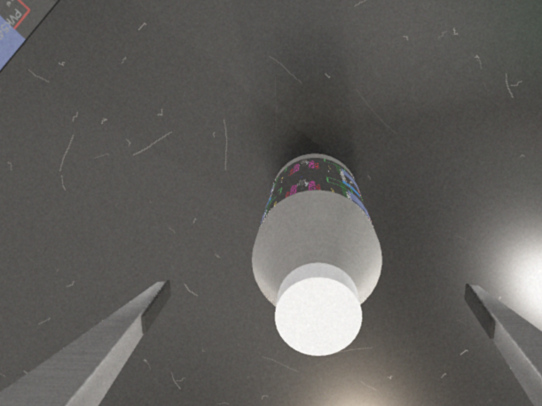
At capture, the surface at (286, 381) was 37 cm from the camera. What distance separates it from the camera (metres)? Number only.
0.37
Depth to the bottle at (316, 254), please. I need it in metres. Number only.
0.186
